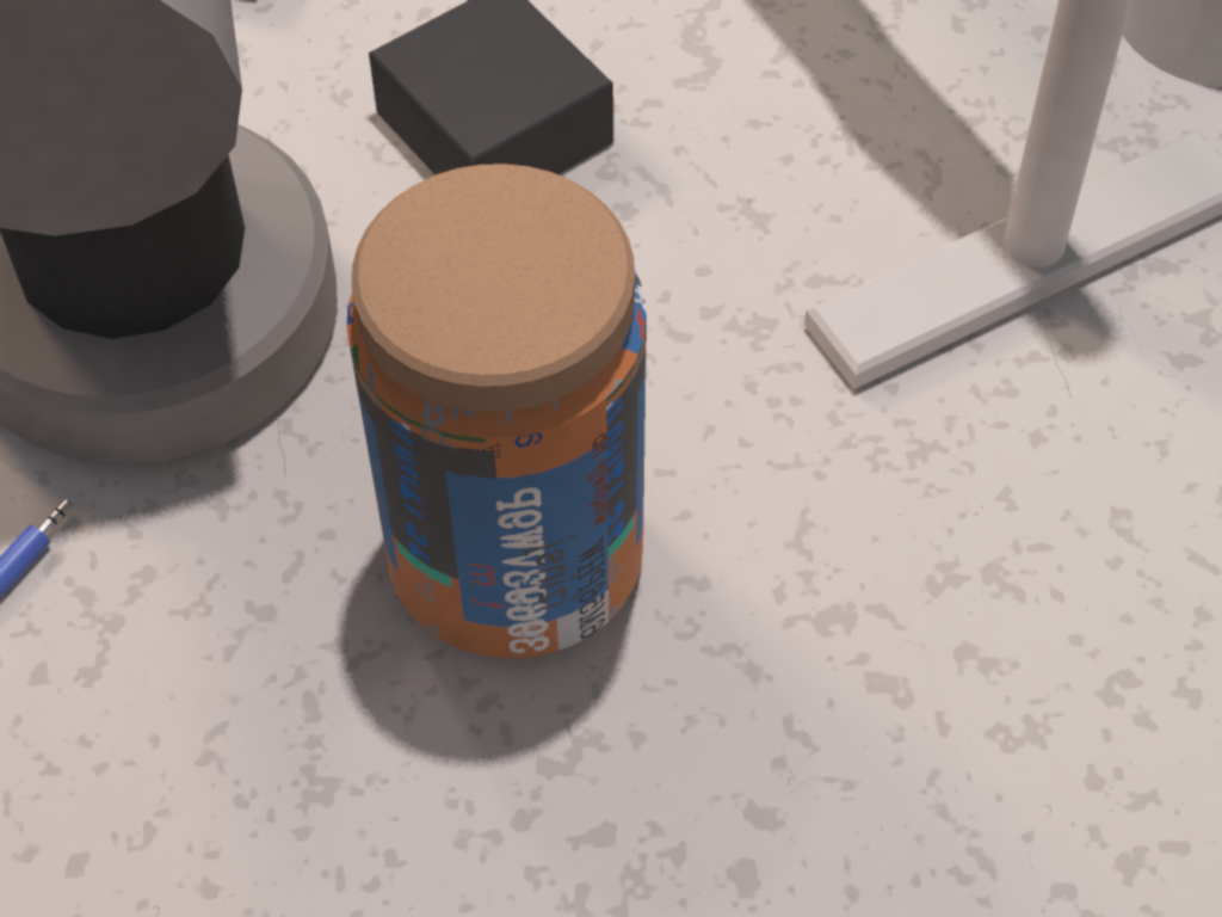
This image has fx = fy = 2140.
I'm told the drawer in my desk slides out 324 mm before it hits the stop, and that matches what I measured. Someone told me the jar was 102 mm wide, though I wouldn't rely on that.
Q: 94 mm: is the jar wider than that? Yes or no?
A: no
